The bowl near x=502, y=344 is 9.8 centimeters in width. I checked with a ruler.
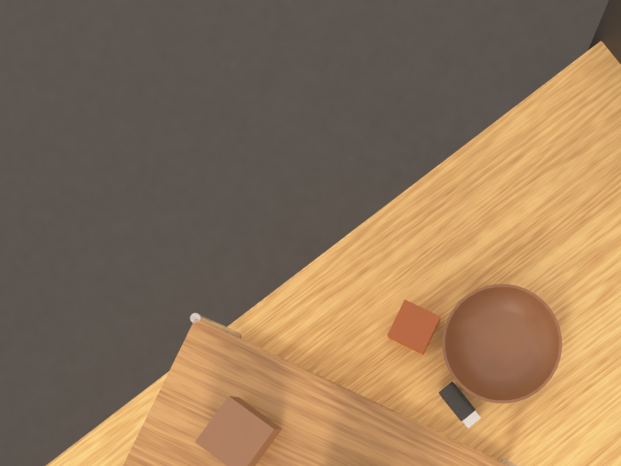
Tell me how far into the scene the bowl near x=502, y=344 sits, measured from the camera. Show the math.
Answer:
Actual size ≈ 9.8 cm (from the question)
Endpoints: (442, 343), (561, 343)
Size in the image = 561 - 442 = 119 px
Focal length ≈ 1040 px
Depth = focal length × actual size / size in the image = 1040 × 9.8 / 119 = 85.6 cm
